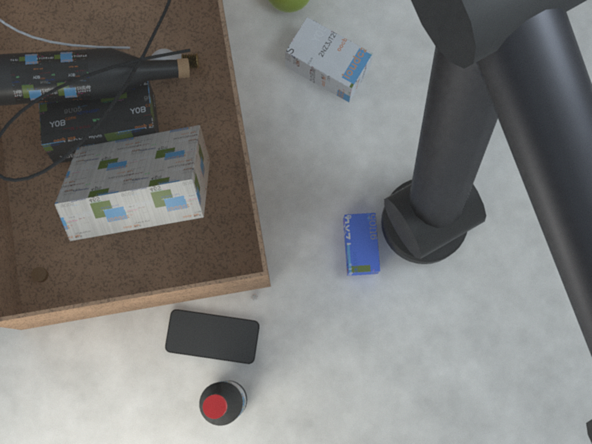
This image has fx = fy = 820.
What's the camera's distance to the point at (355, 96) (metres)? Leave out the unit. 1.372
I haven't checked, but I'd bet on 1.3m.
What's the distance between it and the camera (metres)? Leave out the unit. 1.372
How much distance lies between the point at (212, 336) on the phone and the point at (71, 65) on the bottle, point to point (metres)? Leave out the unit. 0.464
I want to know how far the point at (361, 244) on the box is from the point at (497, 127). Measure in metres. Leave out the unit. 0.31
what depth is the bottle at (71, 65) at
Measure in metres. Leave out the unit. 1.217
